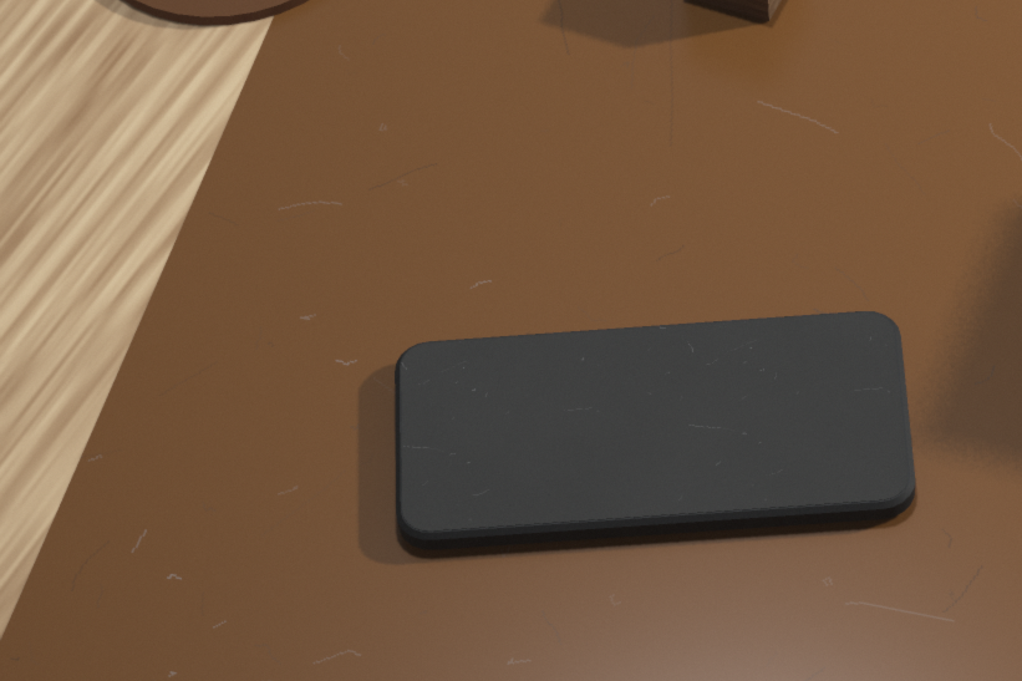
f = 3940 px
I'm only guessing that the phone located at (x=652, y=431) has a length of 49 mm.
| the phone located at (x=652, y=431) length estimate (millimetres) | 149 |
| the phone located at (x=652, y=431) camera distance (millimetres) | 1143 |
